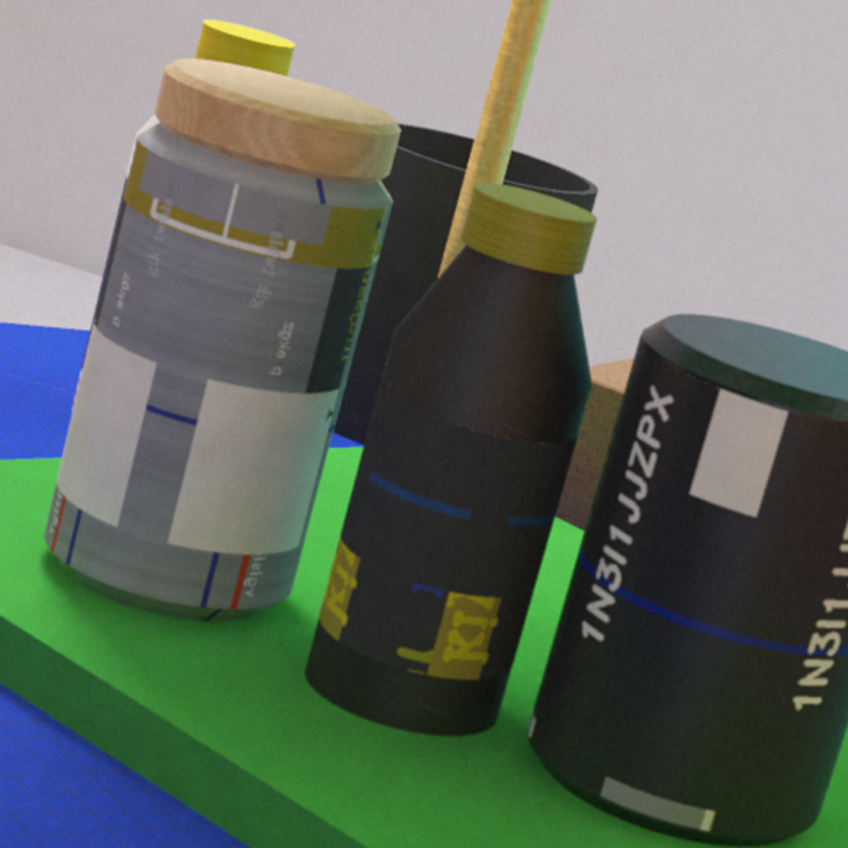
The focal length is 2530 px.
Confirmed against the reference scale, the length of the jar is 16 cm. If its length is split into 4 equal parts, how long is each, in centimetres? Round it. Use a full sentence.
Going by the figure you gave, it's 4 cm.
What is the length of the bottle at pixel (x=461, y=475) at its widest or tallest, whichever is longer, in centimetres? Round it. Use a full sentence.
Along its longest axis, the bottle at pixel (x=461, y=475) measures 15 cm.
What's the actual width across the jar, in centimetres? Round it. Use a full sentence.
In reality, the jar is 7 cm wide.
